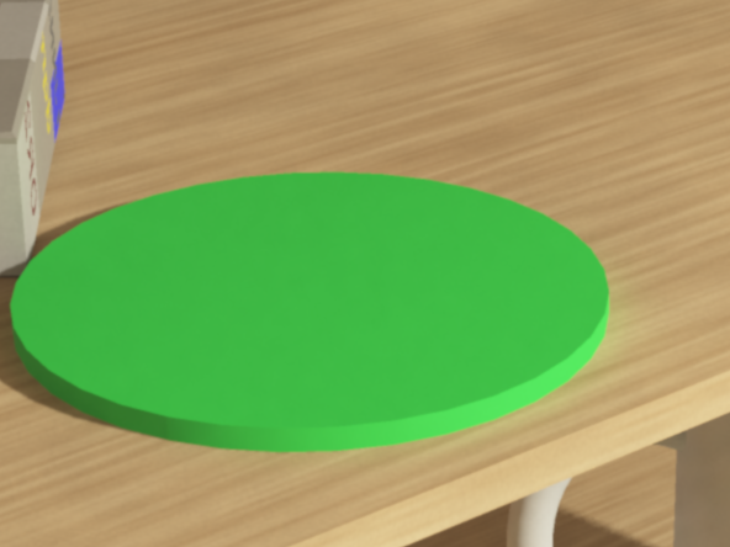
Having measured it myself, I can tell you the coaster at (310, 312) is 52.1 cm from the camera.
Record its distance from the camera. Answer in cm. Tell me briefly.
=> 52.1 cm.
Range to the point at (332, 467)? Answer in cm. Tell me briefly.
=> 47.4 cm.
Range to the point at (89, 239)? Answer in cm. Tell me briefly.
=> That's 55.5 cm.
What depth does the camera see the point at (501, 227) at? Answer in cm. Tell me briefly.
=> 55.7 cm.
